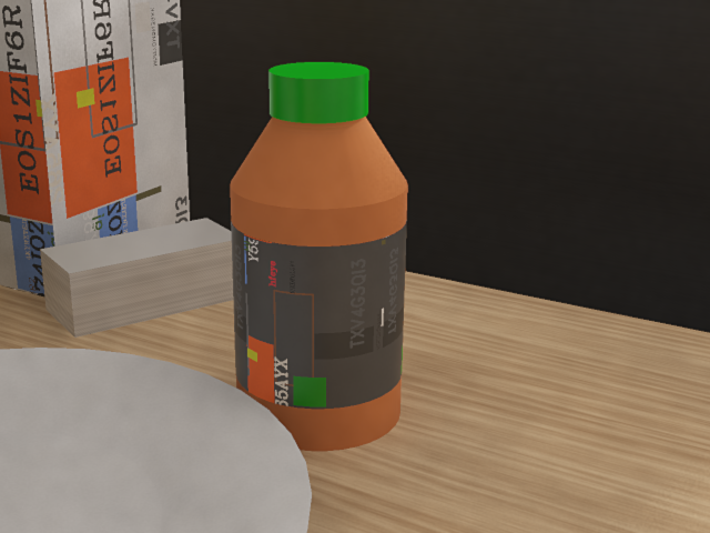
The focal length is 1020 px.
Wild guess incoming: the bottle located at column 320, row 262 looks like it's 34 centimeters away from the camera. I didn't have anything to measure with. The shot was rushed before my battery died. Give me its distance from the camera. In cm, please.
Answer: 29.9 centimetres from the camera.
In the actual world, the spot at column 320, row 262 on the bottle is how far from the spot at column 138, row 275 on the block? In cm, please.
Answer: It's about 13.2 centimetres.
